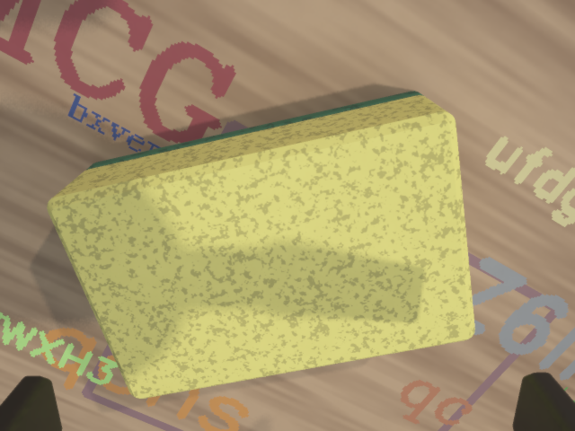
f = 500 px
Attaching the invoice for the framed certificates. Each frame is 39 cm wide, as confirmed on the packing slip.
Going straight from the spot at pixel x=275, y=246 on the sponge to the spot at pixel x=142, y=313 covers 4.1 cm.
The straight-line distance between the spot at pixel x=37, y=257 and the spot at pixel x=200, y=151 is 7.2 cm.
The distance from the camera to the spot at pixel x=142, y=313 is 13.1 cm.
